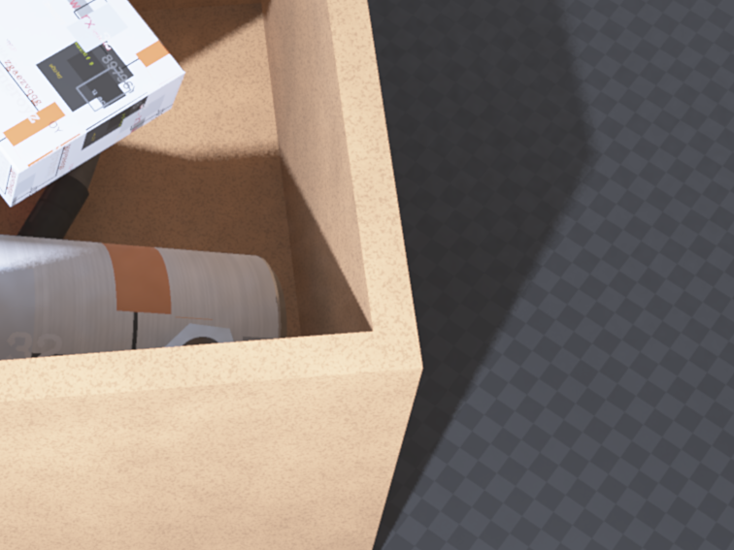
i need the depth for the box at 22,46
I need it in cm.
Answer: About 58.1 cm.
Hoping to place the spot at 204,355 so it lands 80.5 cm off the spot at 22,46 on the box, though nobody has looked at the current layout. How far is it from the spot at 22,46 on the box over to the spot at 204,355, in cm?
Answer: About 15.2 cm.
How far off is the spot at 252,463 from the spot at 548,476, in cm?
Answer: About 20.6 cm.
